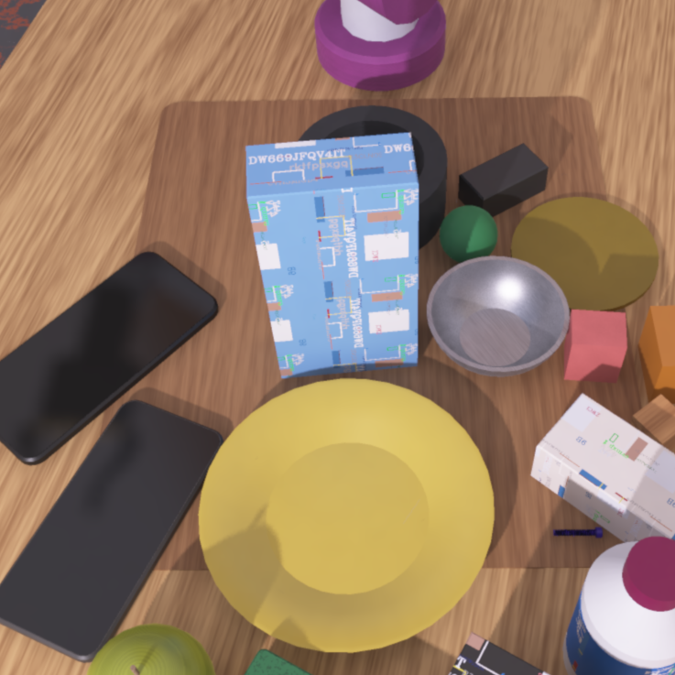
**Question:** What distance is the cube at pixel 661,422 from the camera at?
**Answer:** 60.1 cm

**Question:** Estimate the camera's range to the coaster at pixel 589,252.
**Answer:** 70.1 cm

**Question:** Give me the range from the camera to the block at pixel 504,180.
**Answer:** 71.3 cm

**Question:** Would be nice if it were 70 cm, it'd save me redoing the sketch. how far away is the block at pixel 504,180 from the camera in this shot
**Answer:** 71.3 cm

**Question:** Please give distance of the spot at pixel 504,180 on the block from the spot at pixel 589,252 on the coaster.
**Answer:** 7.7 cm

